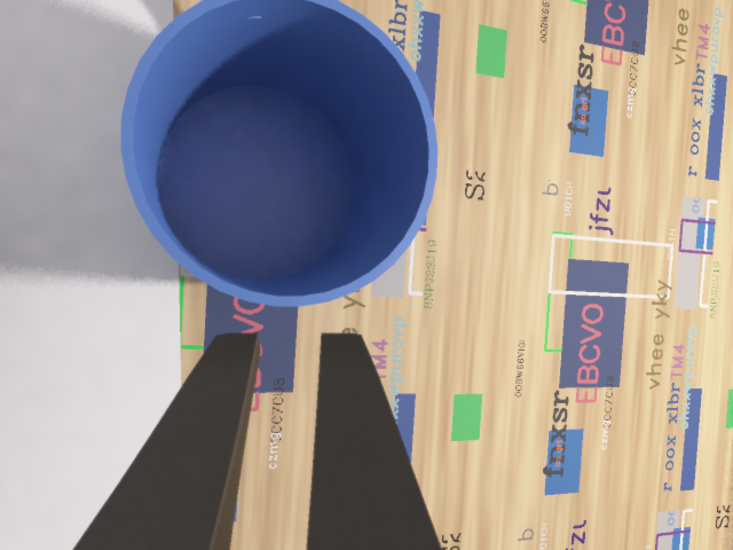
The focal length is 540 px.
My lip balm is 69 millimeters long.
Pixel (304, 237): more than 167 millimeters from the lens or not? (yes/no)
Yes
